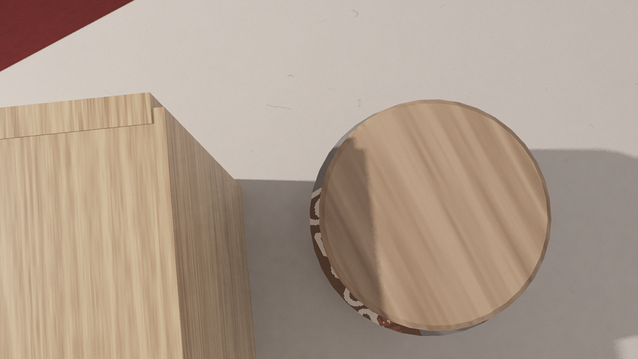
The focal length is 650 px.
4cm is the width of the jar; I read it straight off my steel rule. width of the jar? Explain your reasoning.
Physical size ≈ 4.0 cm (from the question)
So the width is 4.0 cm.
